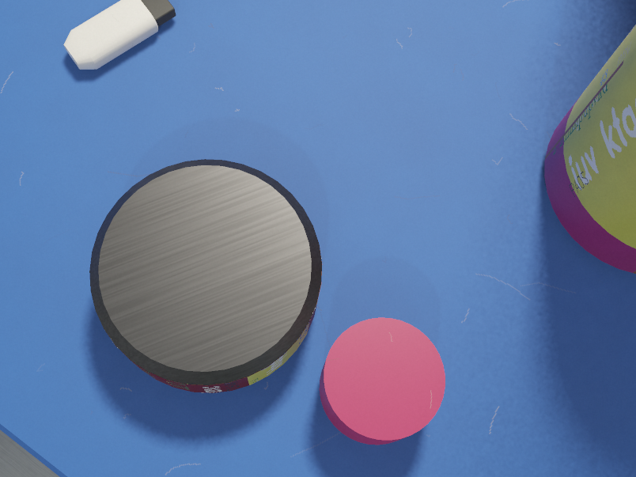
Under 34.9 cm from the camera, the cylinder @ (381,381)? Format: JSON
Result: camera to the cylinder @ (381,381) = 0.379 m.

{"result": false}

